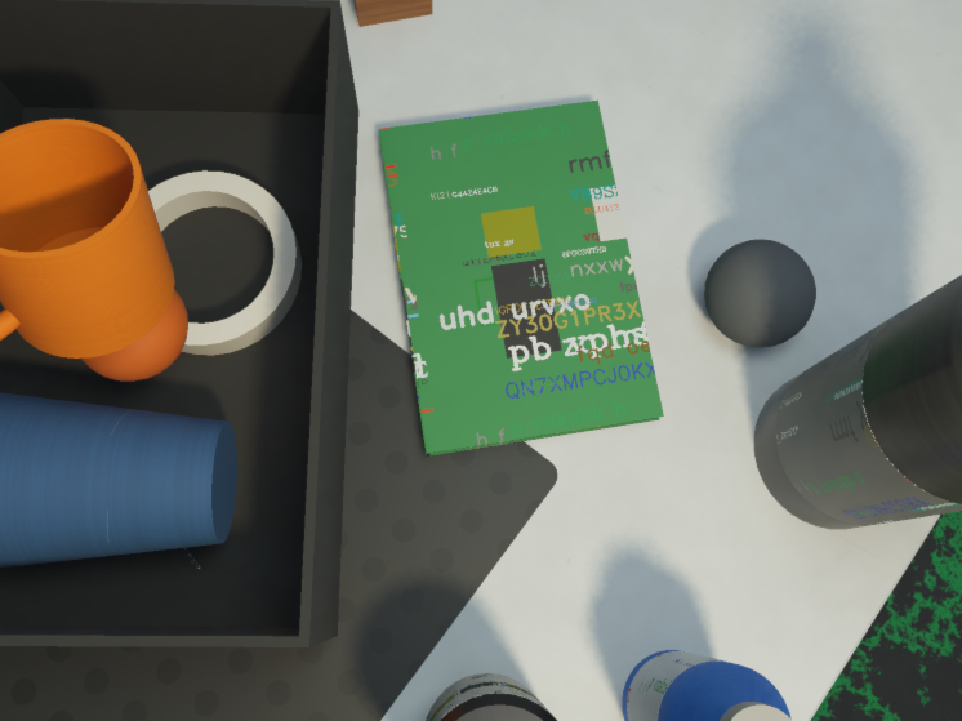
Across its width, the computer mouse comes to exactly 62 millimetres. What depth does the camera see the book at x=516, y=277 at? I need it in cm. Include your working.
Real size ≈ 13.0 cm
Edge pixels: (403, 292), (630, 258)
Size in pixels = √((630 − 403)² + (292 − 258)²) = 230 px
Focal length ≈ 1040 px
Depth = focal length × real size / size in pixels = 1040 × 13.0 / 230 = 58.8 cm
